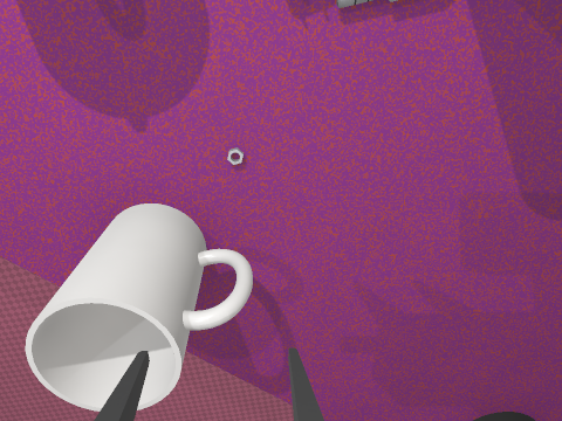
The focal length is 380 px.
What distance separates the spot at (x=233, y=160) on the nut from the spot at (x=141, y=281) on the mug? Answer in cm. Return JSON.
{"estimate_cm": 10.4}
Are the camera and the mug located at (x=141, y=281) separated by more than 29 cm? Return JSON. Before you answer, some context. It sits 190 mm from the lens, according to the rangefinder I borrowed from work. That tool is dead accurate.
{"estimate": false}
